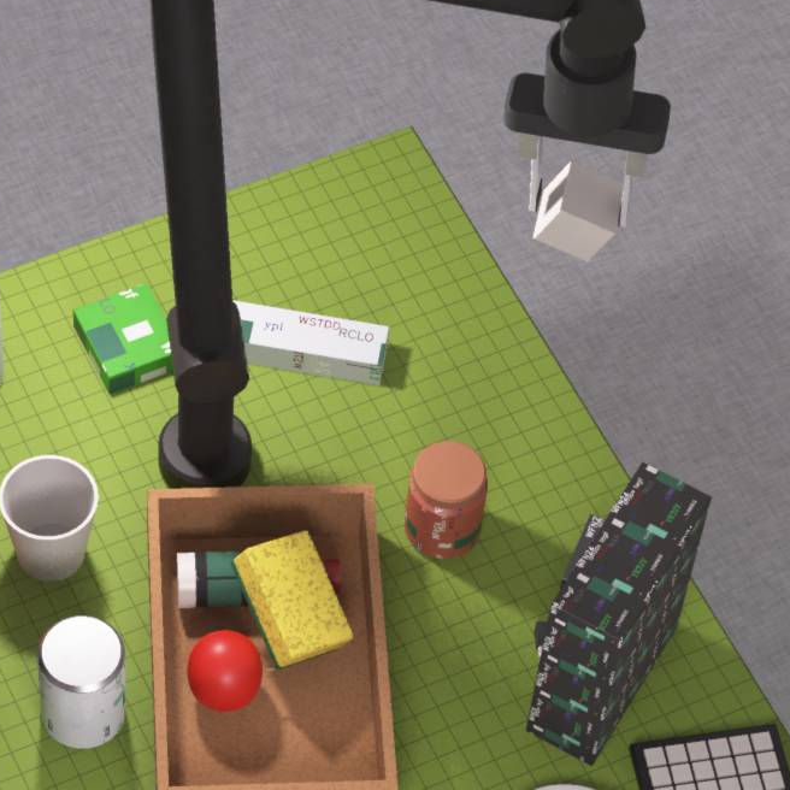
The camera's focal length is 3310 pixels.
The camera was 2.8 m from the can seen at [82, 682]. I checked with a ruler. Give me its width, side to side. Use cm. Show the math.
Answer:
Depth ≈ 280.0 cm (as stated)
Endpoints: (39, 683), (125, 680)
Size in pixels = √((125 - 39)² + (683 - 680)²) = 86 px
Real size = depth × size in pixels / focal length = 280.0 × 86 / 3310 = 7.3 cm
